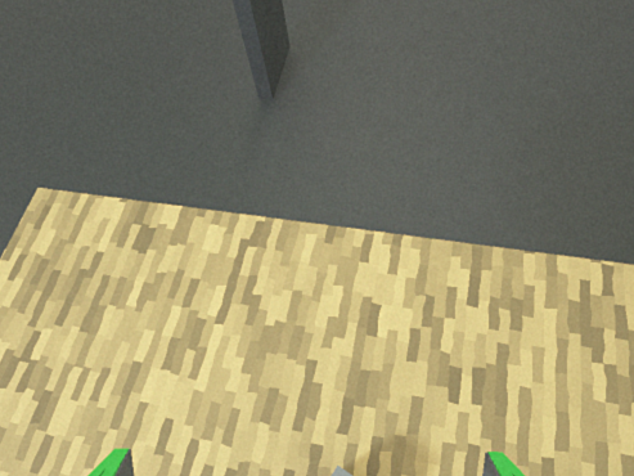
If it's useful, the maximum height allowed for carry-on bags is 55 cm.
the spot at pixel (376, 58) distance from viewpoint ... 155.7 cm
